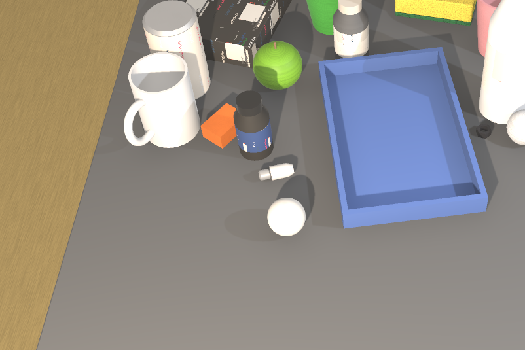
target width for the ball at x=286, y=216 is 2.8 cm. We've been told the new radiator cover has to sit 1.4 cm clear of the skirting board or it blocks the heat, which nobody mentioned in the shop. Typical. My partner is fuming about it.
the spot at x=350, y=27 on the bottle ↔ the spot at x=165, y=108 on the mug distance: 25.7 cm.
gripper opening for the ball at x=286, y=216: 4.2 cm.
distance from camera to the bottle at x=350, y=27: 106.7 cm.
